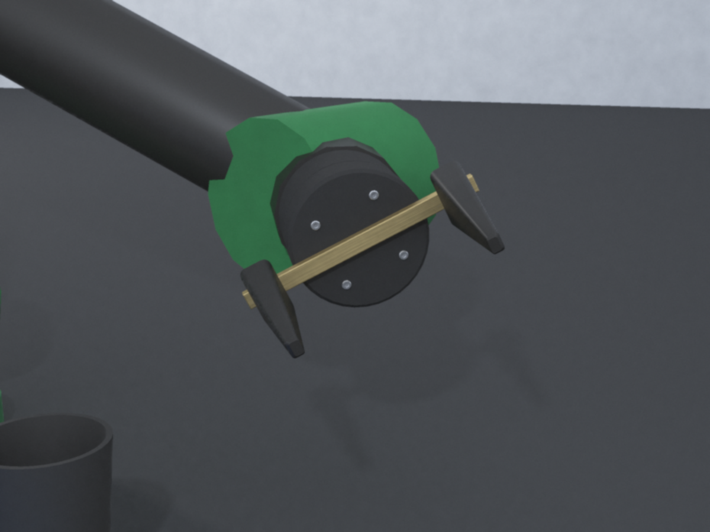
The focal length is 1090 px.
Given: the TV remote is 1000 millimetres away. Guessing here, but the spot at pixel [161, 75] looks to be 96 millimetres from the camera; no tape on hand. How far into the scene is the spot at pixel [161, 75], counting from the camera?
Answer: 678 millimetres
